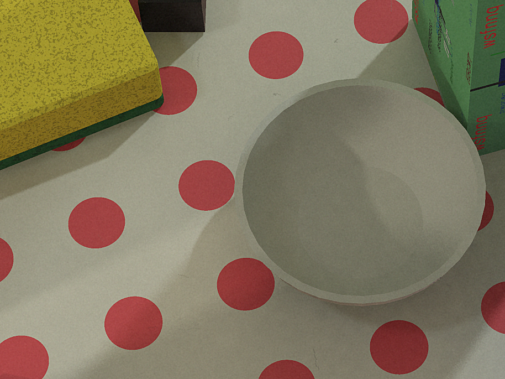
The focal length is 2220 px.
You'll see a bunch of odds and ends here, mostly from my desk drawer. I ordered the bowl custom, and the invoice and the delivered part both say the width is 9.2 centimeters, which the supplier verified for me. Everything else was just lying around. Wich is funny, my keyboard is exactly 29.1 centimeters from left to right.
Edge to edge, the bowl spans 9.2 centimeters.
